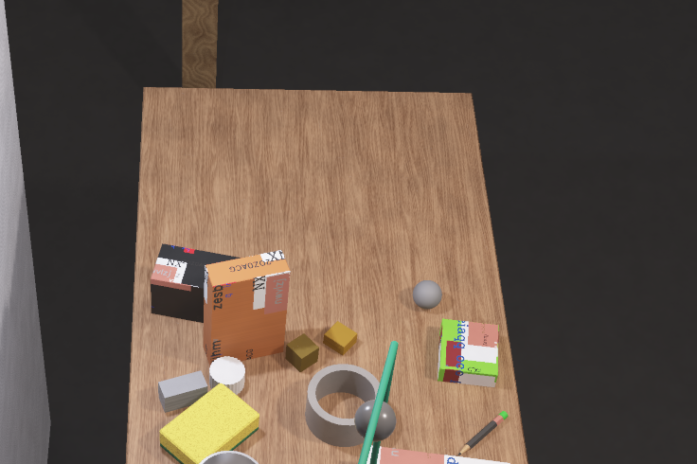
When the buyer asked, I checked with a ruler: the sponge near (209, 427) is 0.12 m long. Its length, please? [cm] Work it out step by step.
Real size ≈ 12.0 cm (your figure)
There's nothing to calculate: the length is 12.0 cm.
